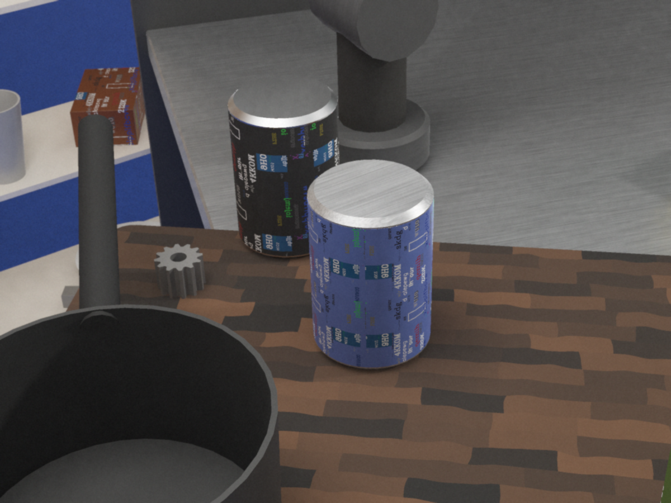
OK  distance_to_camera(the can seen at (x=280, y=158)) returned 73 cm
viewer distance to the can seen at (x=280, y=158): 73 cm
